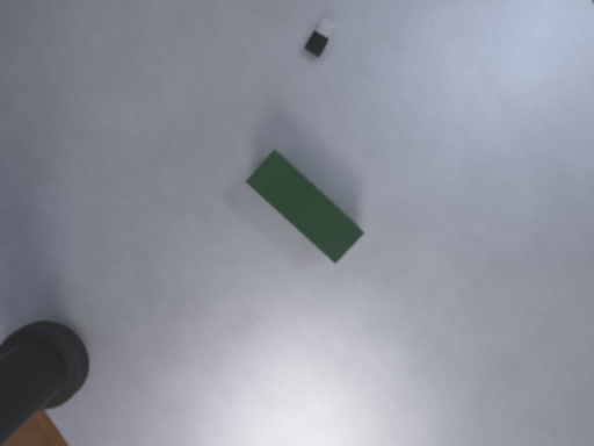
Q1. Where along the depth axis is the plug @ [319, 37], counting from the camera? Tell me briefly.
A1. Maybe 44.1 centimeters.

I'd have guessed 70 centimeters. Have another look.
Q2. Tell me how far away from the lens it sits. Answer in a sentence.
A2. The depth is 44.1 centimeters.

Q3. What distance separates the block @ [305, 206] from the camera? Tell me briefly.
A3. 42.1 centimeters, roughly.

